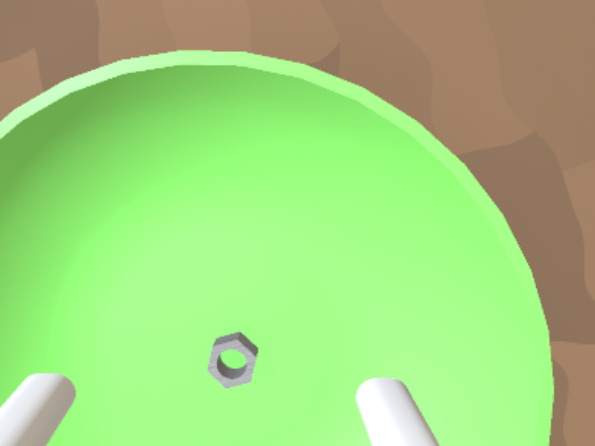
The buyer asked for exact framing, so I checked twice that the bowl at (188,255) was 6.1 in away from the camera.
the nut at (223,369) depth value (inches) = 6.1
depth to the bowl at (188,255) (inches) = 6.1
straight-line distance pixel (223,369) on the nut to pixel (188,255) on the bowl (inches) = 1.6
